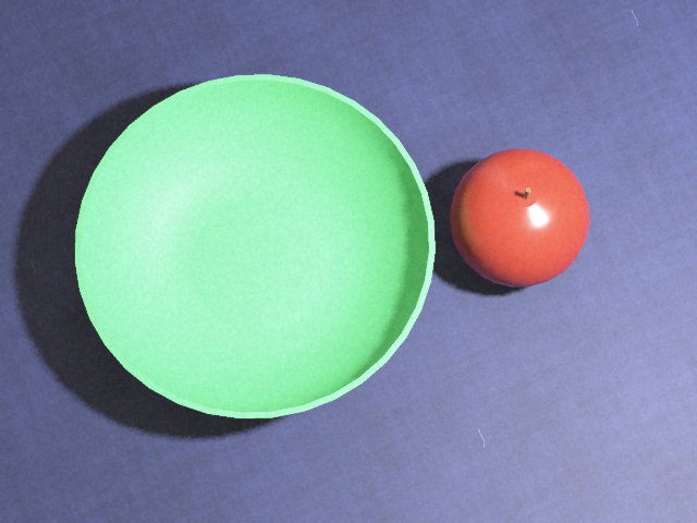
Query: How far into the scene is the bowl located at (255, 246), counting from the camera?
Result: About 0.779 metres from the camera.
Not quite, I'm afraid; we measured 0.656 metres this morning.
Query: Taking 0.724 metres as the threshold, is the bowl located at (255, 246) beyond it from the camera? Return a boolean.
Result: false
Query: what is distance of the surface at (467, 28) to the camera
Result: 0.69 metres from the camera.
